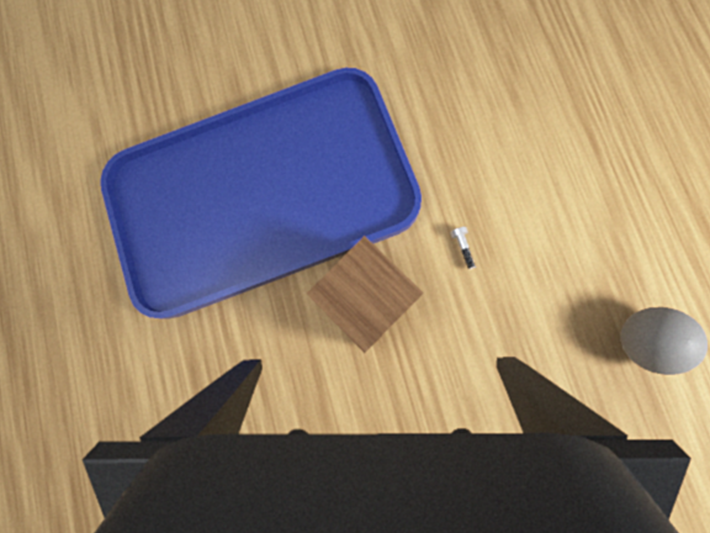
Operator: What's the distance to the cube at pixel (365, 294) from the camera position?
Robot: 19.8cm
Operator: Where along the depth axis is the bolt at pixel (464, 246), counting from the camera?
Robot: 23.5cm
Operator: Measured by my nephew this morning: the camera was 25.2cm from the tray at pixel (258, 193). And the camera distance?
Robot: 25.2cm
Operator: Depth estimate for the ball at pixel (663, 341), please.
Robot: 18.3cm
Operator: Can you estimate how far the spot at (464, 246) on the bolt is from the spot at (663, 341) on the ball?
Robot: 11.7cm
